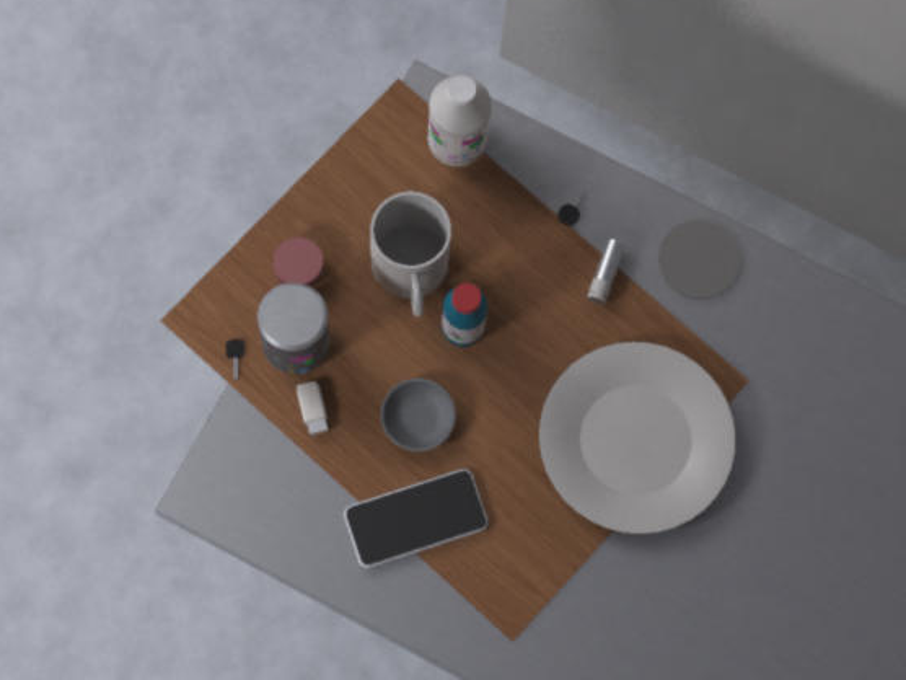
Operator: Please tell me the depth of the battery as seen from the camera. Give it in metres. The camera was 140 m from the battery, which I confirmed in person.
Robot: It looks closer to 2.72 m, so I'd double-check that 140 m.
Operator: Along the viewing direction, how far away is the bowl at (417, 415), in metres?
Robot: 2.69 m
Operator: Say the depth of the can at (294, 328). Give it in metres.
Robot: 2.61 m
